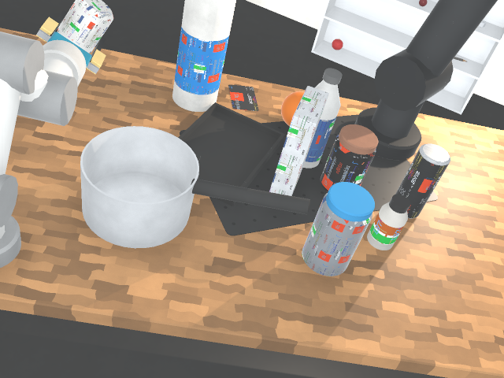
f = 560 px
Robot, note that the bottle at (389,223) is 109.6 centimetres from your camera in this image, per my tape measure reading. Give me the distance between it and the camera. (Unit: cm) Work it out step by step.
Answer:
Depth ≈ 109.6 cm (your figure)
There's nothing to calculate: the depth is 109.6 cm.
